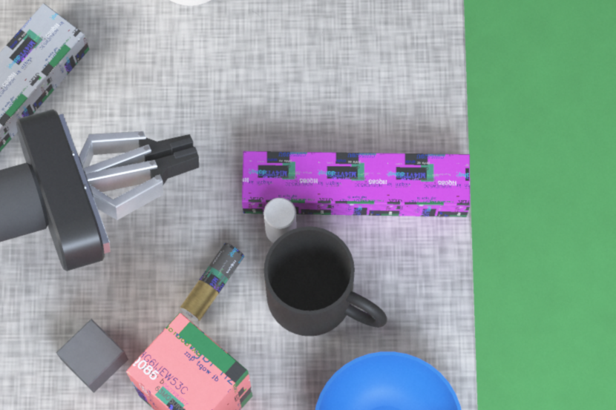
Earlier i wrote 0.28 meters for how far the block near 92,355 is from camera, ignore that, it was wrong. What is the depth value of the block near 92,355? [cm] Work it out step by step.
Physical size: about 4.7 cm
Edge pixels: (72, 335), (111, 374)
Size in the image = sqrt((111 - 72)^2 + (374 - 335)^2) = 55 px
Focal length: about 1780 px
Distance from the camera = focal length * physical size / size in the image = 1780 * 4.7 / 55 = 152.1 cm
